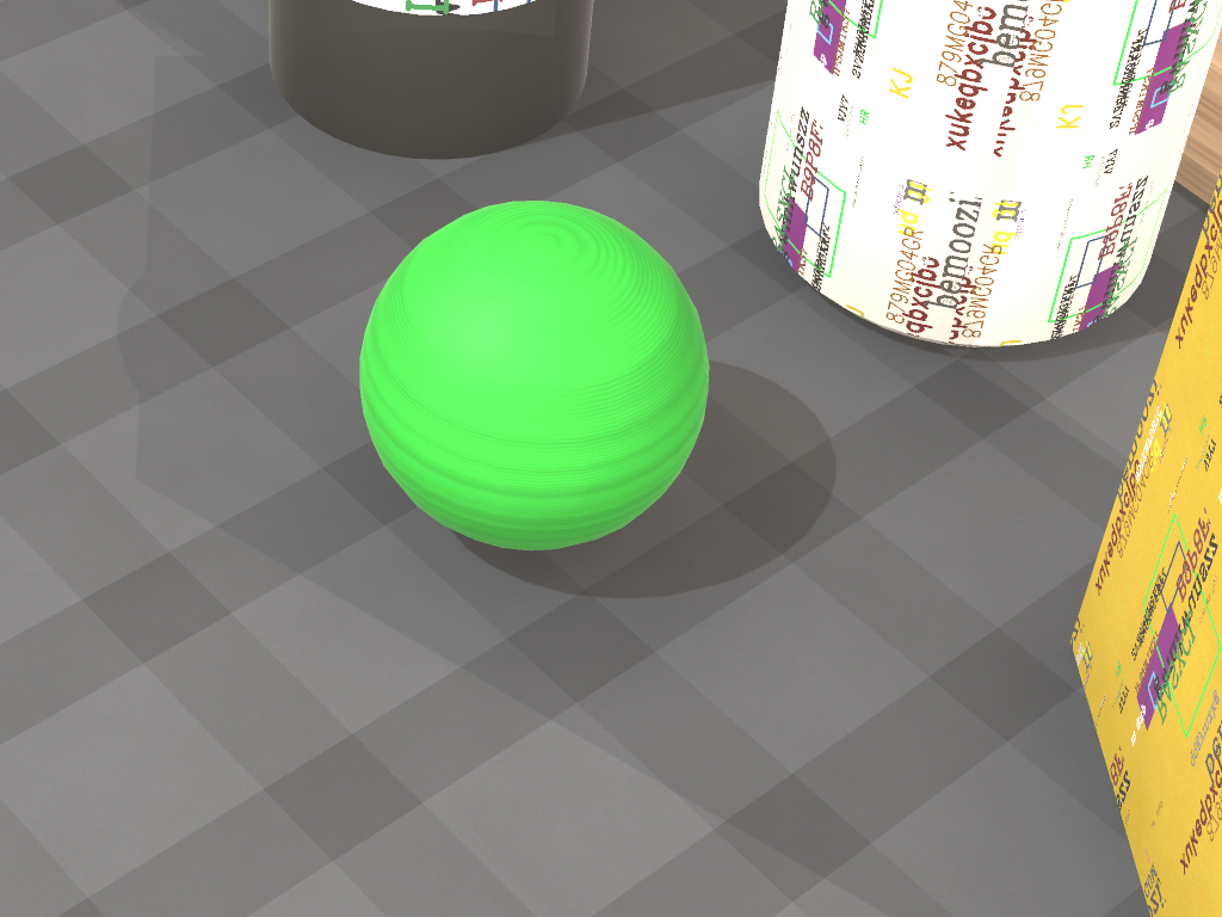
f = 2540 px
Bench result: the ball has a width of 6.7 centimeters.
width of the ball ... 6.7 centimeters
